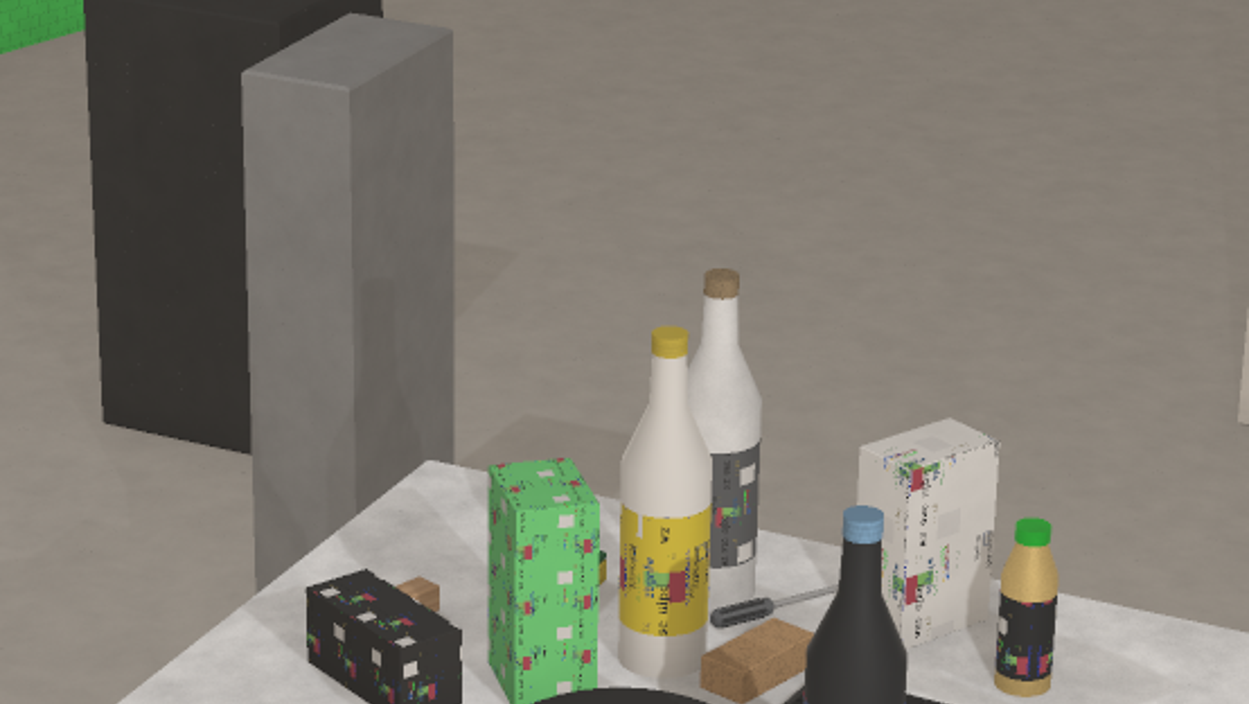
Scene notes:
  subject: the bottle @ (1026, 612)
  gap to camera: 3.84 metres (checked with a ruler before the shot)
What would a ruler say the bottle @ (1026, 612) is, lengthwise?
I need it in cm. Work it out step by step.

Depth ≈ 384.0 cm (your figure)
Edges: (1021, 696), (1034, 518)
Size in pixels = √((1034 - 1021)² + (696 - 518)²) = 178 px
Focal length ≈ 3620 px
Physical size = depth · size in pixels / focal length = 384.0 · 178 / 3620 = 18.9 cm
